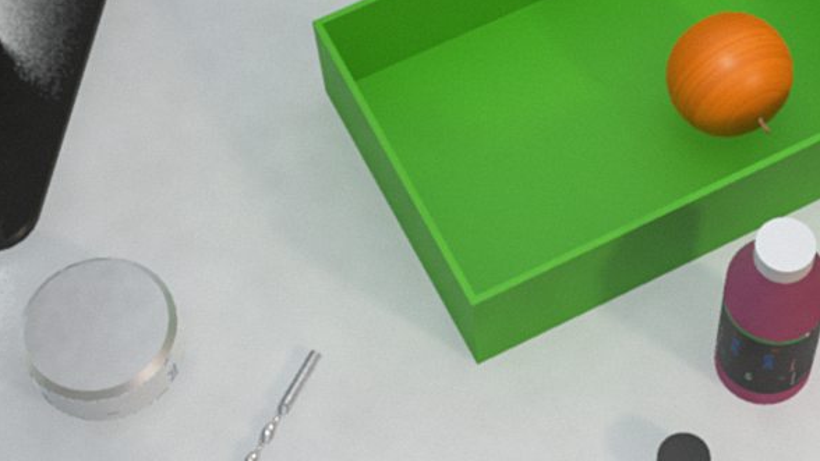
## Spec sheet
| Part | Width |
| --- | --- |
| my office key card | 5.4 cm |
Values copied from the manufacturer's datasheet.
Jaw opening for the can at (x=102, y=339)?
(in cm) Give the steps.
Distance ≈ 111.0 cm
Opposite edges: (31, 374), (174, 303)
Size in pixels = √((174 - 31)² + (374 - 303)²) = 160 px
Focal length ≈ 2080 px
Real size = distance × size in pixels / focal length = 111.0 × 160 / 2080 = 8.5 cm
